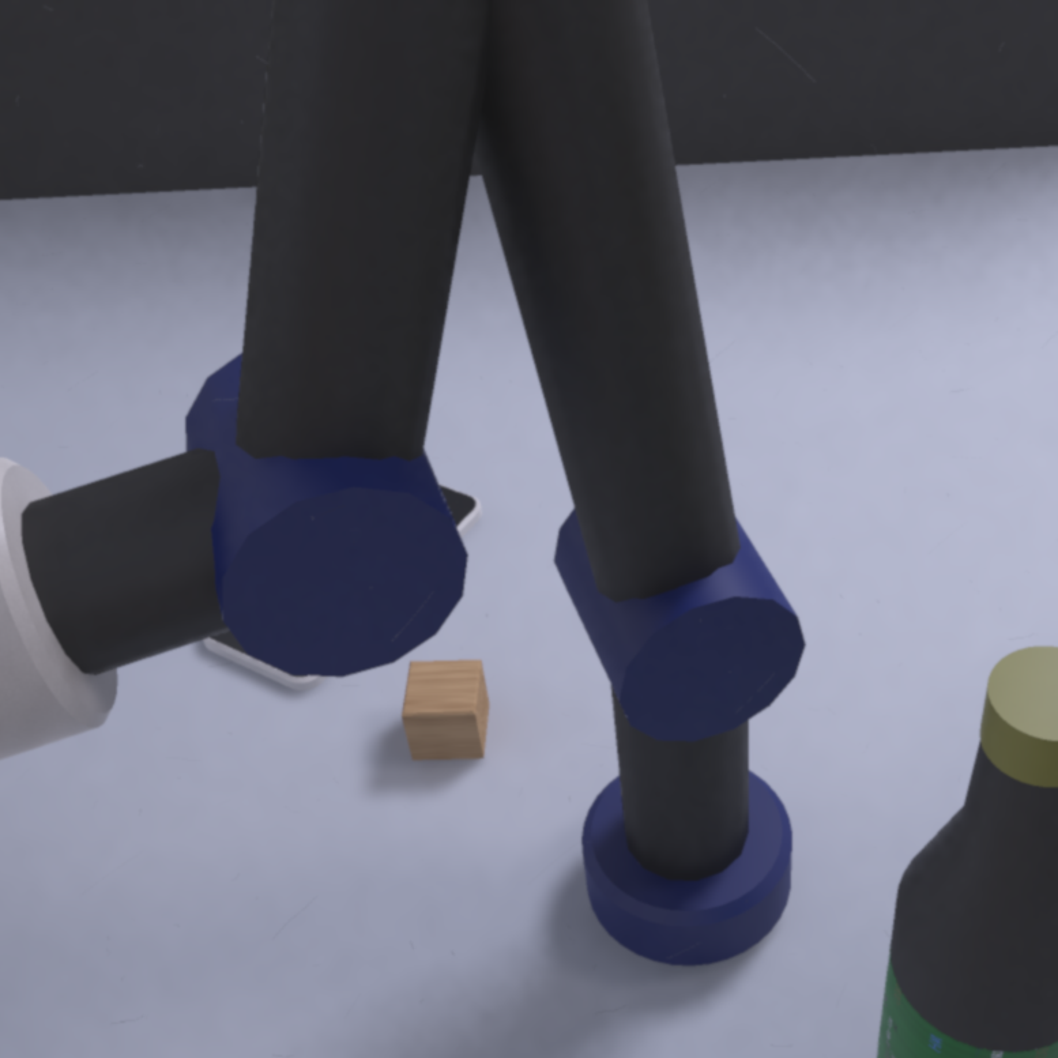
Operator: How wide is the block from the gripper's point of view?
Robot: approximately 1.4 inches
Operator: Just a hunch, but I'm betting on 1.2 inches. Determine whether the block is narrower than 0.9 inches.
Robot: no
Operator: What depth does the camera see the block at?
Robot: approximately 24.8 inches
